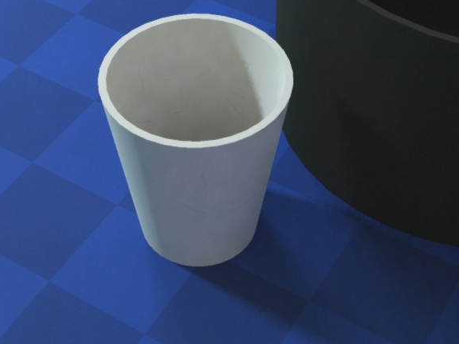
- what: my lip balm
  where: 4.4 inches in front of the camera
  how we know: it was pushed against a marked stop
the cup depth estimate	16.3 inches
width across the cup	2.7 inches
